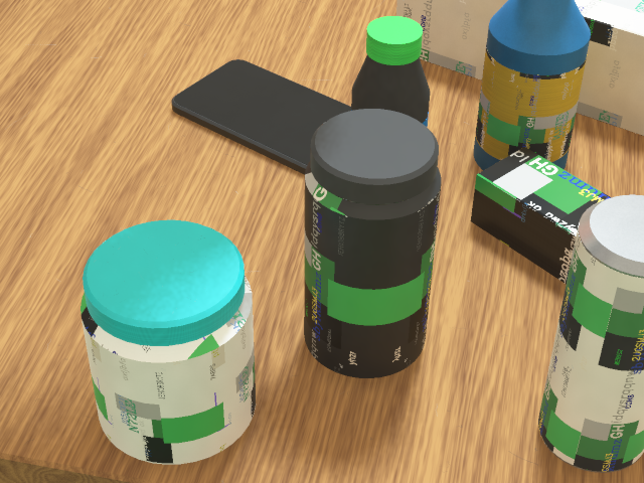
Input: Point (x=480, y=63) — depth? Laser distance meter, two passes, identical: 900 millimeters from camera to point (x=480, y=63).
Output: 900 millimeters
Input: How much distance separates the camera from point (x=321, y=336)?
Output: 649 millimeters
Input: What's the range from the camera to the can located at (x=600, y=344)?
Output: 553 millimeters
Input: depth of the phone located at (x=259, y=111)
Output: 856 millimeters
